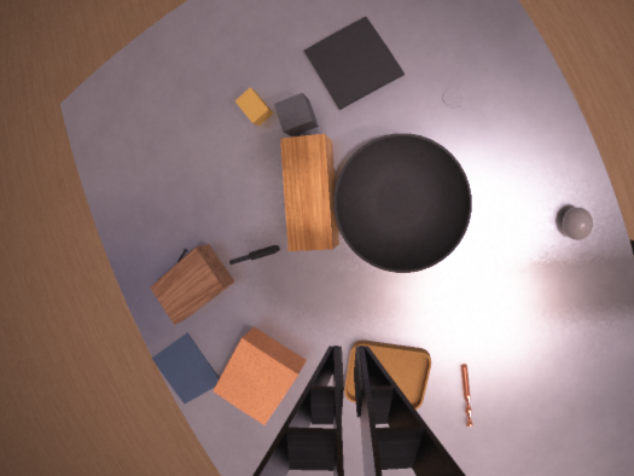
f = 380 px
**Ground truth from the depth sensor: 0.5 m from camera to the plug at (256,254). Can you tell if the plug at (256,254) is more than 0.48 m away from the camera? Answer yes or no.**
Yes.

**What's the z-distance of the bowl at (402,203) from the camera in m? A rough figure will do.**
About 0.46 m.

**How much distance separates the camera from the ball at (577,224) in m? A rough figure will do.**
About 0.38 m.

